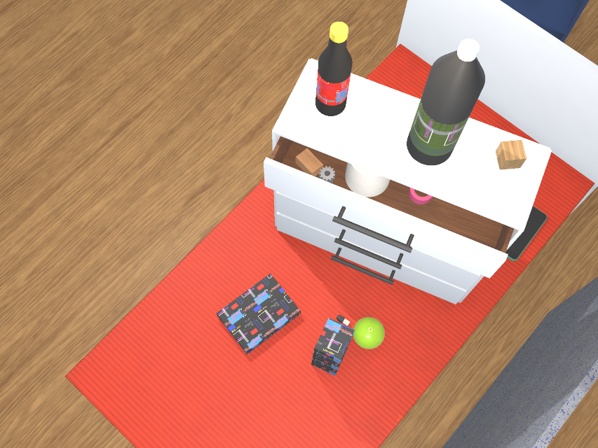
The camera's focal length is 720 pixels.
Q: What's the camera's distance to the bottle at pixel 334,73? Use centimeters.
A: About 124.6 cm
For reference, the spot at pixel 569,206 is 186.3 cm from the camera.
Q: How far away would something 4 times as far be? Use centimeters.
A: 745.2 cm
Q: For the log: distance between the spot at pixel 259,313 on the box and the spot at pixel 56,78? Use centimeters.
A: About 178.5 cm
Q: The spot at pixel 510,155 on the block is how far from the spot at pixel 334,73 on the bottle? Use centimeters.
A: About 35.8 cm
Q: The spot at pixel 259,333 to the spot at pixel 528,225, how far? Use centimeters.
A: About 73.5 cm
